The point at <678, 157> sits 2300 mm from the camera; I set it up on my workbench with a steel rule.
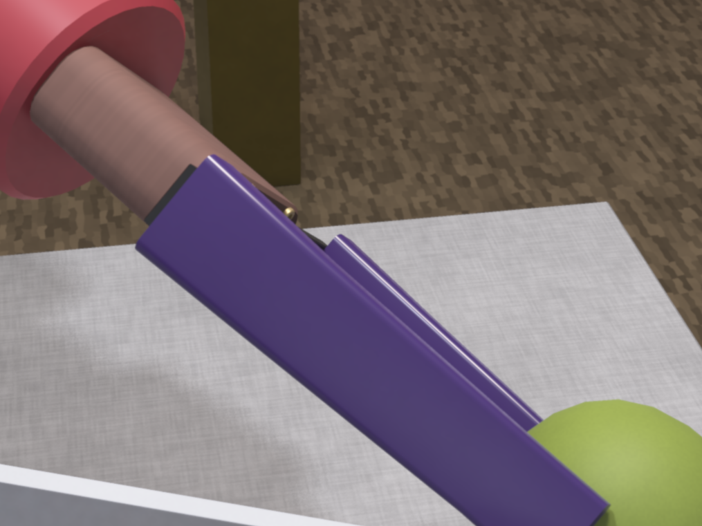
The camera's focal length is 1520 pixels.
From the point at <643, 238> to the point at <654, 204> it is 96 mm.
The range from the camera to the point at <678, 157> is 2300 mm.
